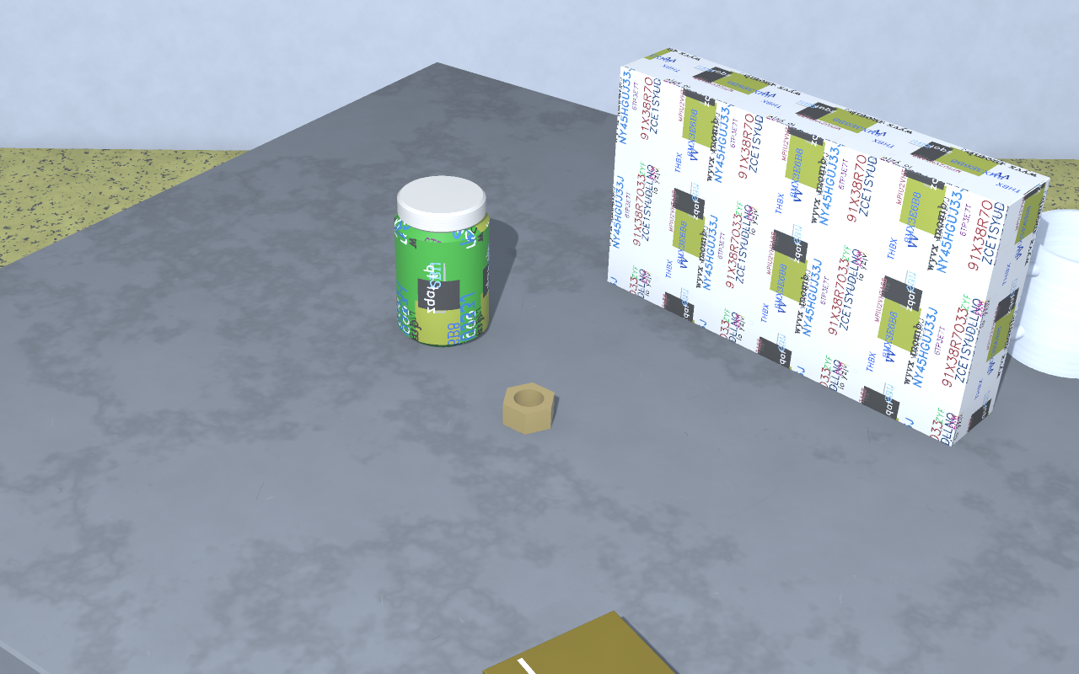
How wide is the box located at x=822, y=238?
Probably around 0.187m.

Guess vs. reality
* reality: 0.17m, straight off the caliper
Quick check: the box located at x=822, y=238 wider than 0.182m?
no

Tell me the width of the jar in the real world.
0.059m

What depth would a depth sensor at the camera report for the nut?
It's 0.83m away.

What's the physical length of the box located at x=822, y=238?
0.278m end to end.

